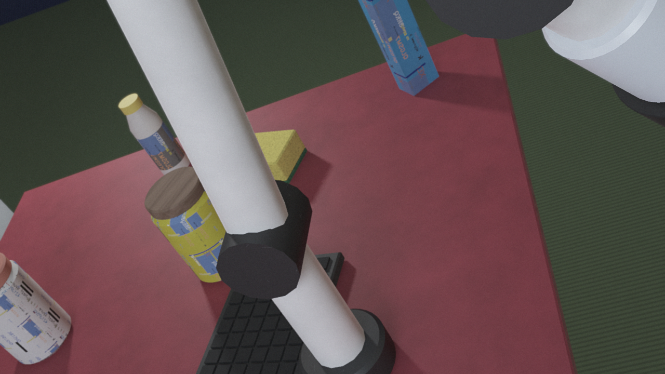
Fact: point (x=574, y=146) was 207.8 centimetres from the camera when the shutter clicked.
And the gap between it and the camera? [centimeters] 207.8 cm
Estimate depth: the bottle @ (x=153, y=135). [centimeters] 111.7 cm
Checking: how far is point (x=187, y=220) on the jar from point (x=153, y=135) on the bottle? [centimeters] 28.5 cm
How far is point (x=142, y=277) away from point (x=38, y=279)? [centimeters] 20.1 cm
